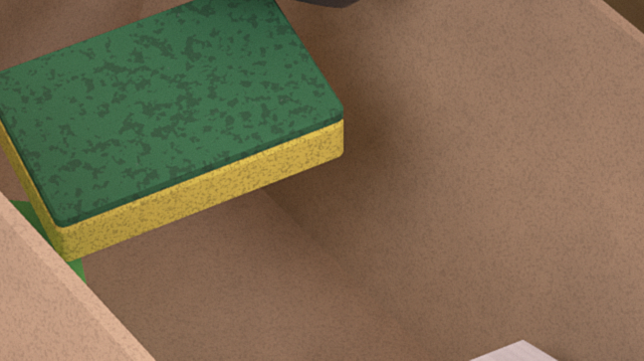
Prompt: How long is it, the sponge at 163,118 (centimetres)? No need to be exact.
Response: 11

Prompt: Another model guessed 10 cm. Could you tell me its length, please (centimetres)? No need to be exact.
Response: 11

